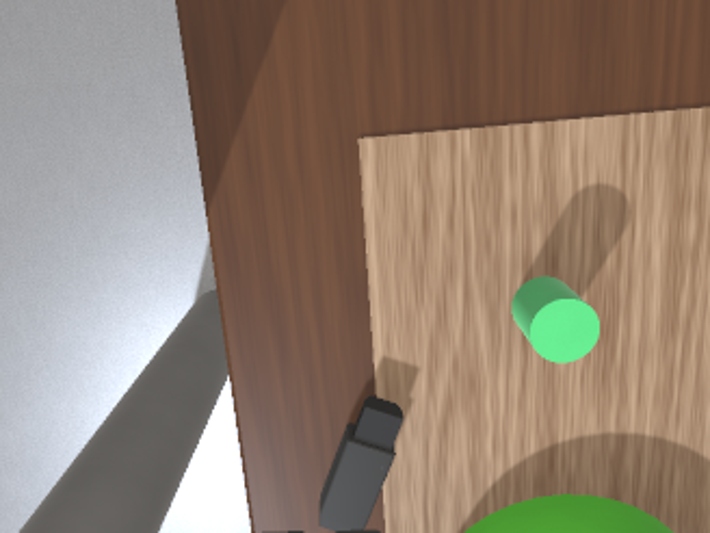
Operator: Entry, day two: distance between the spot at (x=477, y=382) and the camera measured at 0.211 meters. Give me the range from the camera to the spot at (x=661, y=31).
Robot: The camera is 0.187 meters from the spot at (x=661, y=31).
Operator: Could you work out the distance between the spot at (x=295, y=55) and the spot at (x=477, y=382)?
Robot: Straight line: 0.113 meters.
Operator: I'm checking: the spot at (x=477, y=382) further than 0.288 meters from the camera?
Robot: No
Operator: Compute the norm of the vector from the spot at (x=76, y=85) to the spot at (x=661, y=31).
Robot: Straight line: 0.705 meters.
